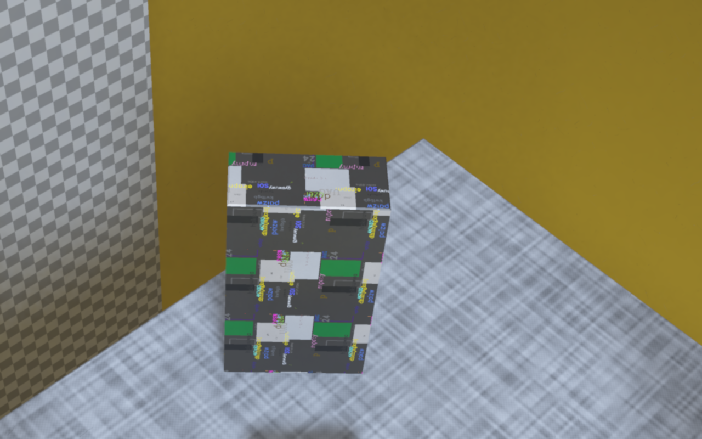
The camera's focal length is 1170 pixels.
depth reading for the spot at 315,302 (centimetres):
69.1
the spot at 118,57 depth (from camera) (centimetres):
114.7
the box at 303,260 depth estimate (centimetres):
66.2
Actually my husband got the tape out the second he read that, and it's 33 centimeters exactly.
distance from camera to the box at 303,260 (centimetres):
33
